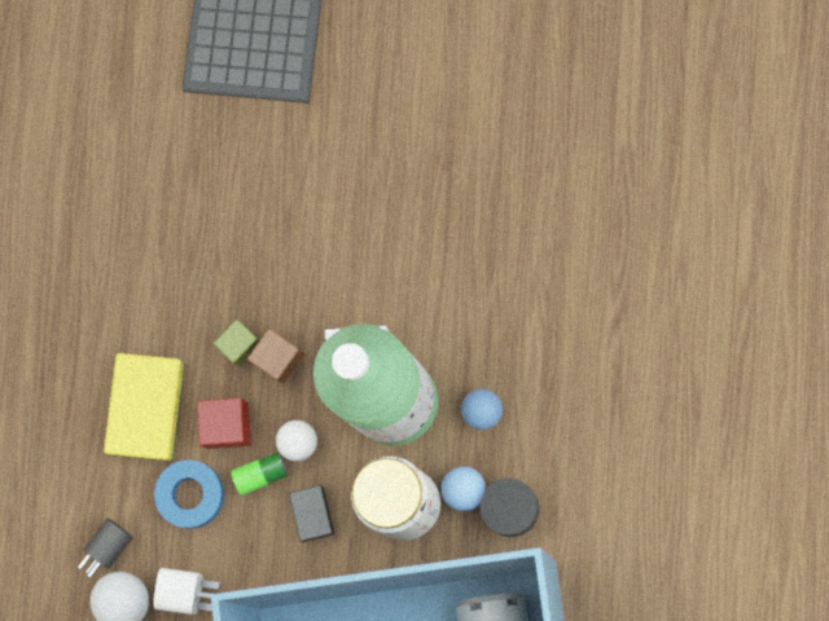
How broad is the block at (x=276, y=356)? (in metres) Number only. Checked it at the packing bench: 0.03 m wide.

0.03

